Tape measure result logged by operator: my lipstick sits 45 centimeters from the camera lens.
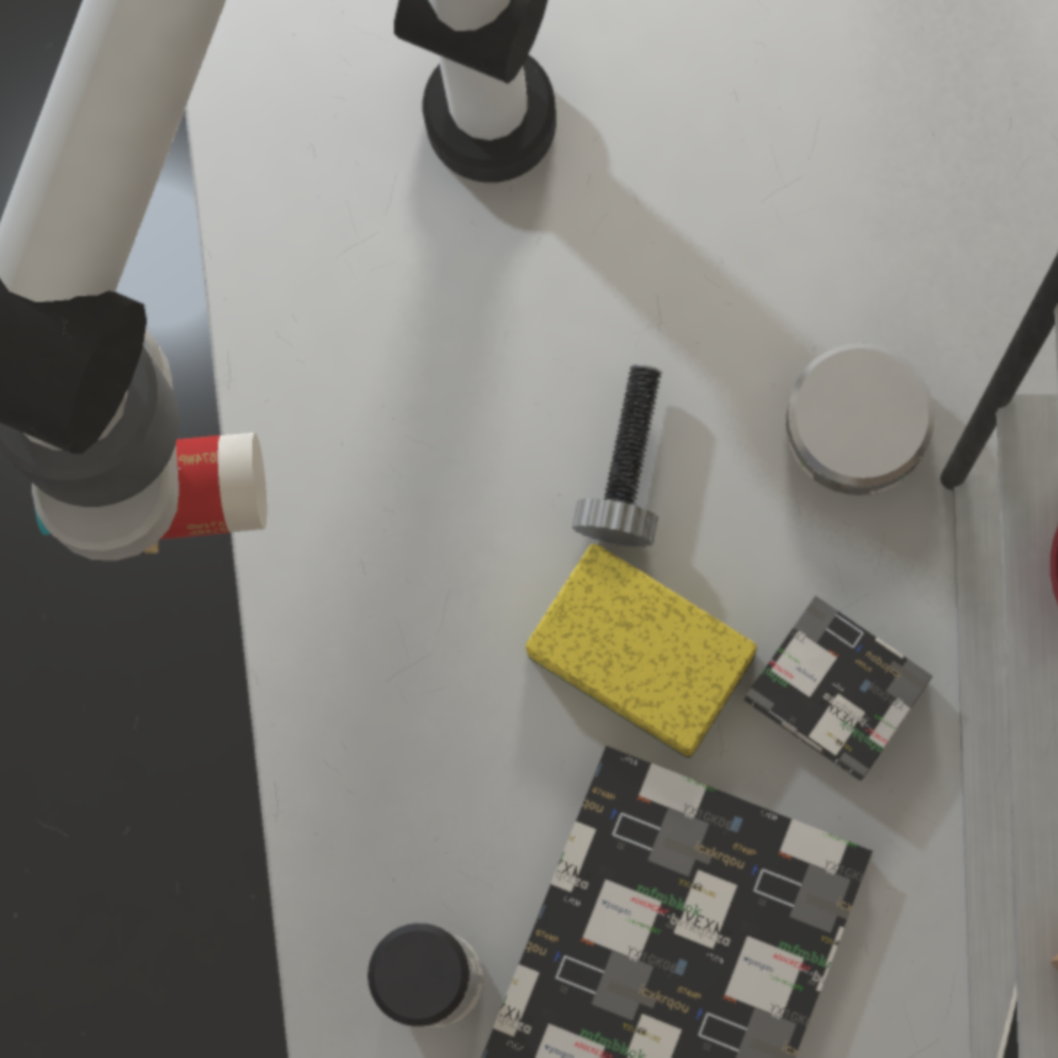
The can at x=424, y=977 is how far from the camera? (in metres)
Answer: Its depth is about 1.36 m.
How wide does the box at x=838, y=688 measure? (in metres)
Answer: Approximately 0.08 m.
